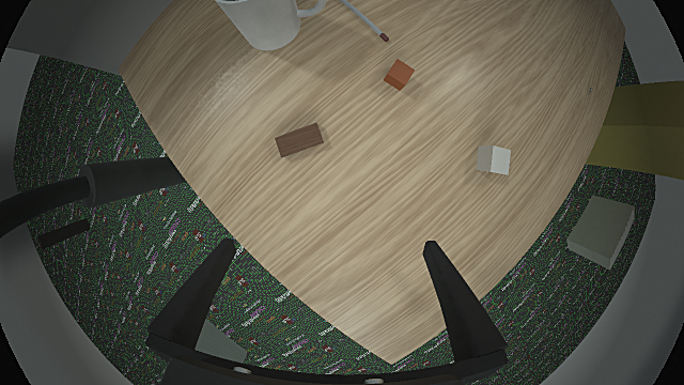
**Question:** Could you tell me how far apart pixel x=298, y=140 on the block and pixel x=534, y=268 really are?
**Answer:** 1863 mm

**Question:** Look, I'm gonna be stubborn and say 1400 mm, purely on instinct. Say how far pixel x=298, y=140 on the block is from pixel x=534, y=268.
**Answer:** 1863 mm

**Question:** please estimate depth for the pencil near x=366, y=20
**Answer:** 238 mm

